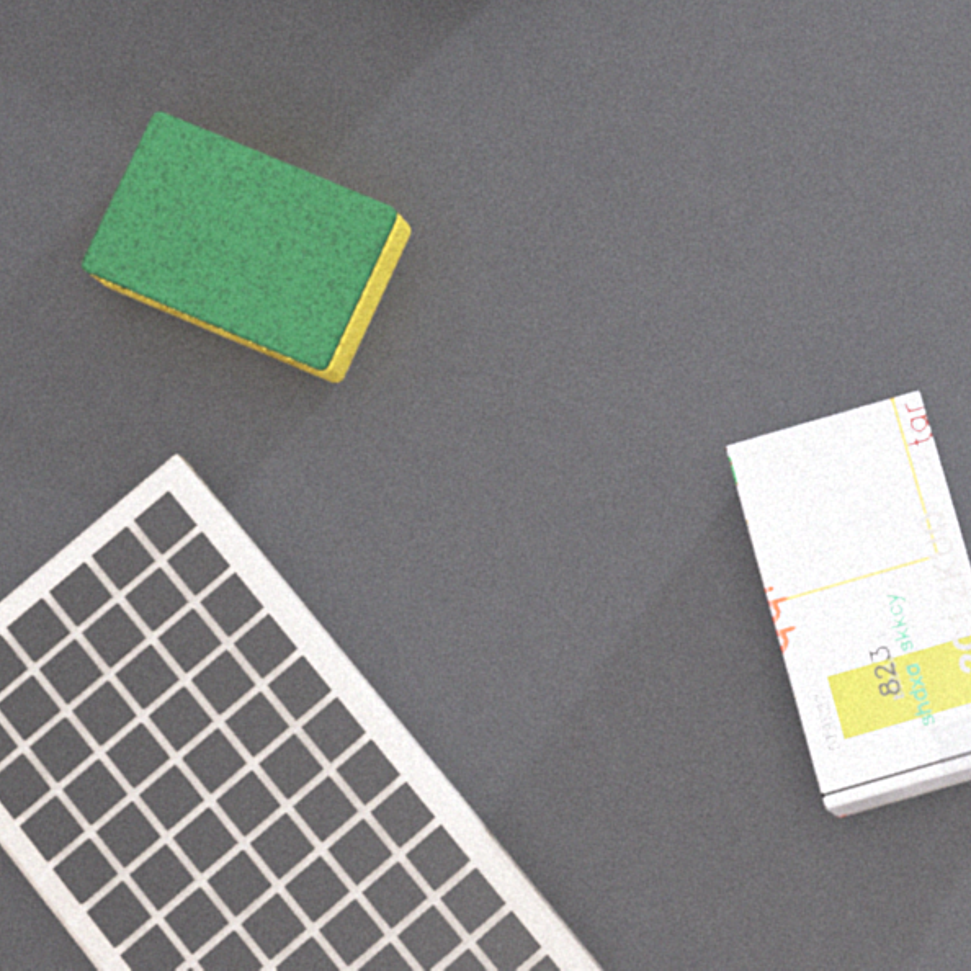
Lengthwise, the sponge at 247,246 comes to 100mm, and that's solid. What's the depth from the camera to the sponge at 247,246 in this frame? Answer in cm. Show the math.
Physical span ≈ 10.0 cm (your figure)
Edge pixels: (117, 190), (377, 301)
Span in pixels = √((377 − 117)² + (301 − 190)²) = 283 px
Focal length ≈ 3100 px
Depth = focal length × physical span ÷ span in pixels = 3100 × 10.0 ÷ 283 = 109.5 cm
